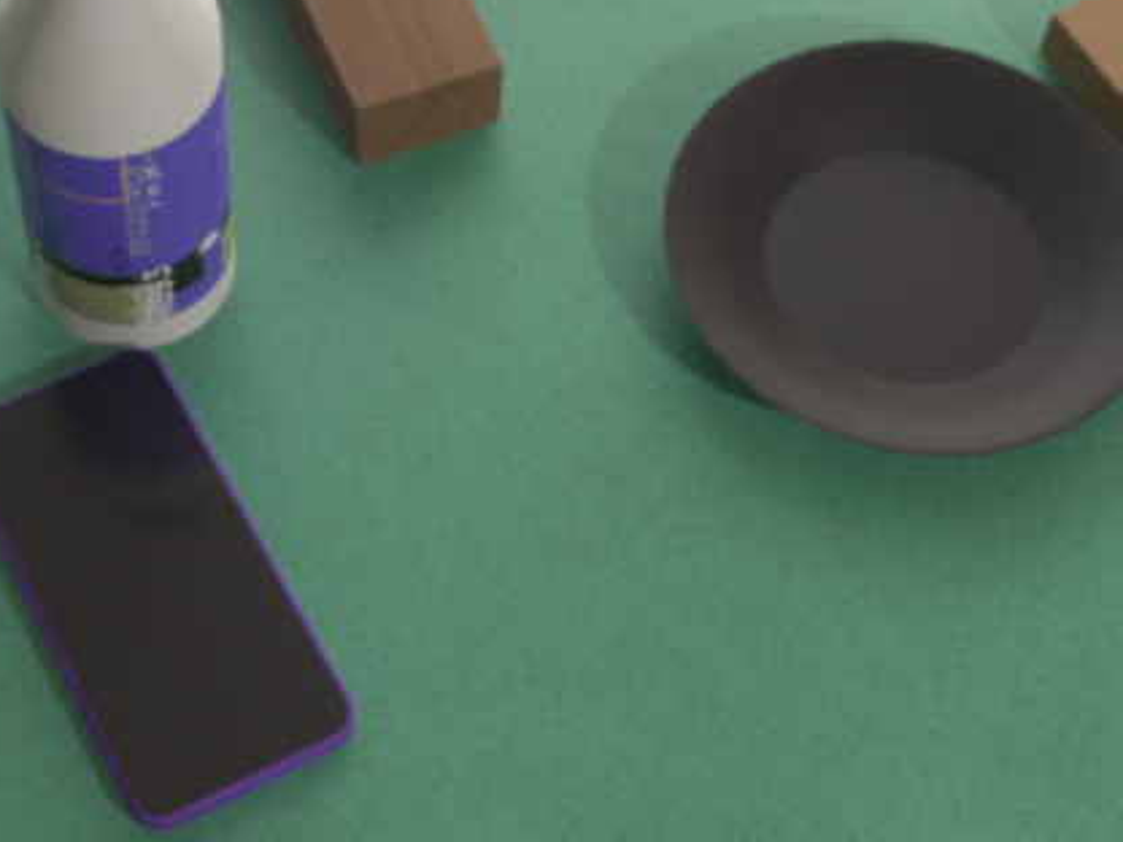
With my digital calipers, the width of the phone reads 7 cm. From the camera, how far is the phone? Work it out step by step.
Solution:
Physical span = 7.0 cm (given)
Opposite edges: (43, 638), (255, 532)
Span in the image = √((255 - 43)² + (638 - 532)²) = 237 px
Focal length ≈ 2530 px
Distance from the camera = focal length · physical span / span in the image = 2530 · 7.0 / 237 = 74.7 cm
